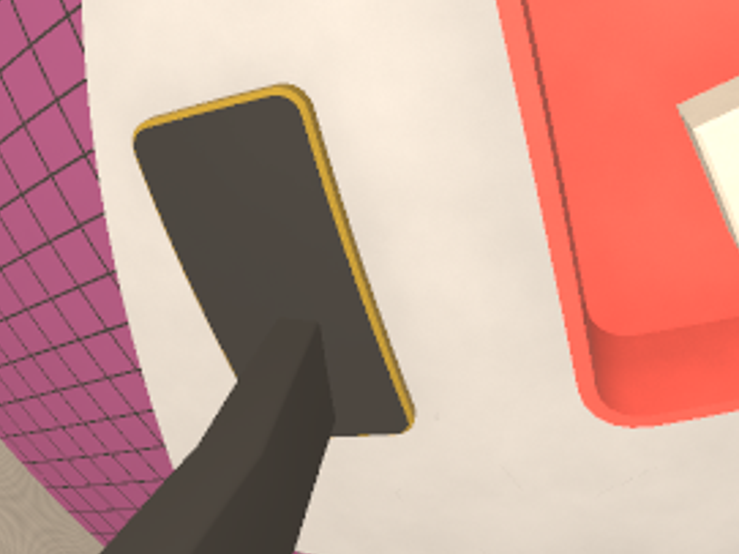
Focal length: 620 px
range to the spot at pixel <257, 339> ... 9.6 inches
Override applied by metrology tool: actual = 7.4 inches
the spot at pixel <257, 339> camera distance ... 7.4 inches
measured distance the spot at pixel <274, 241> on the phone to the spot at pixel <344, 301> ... 1 inch
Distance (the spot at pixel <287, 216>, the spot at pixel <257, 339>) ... 1.8 inches
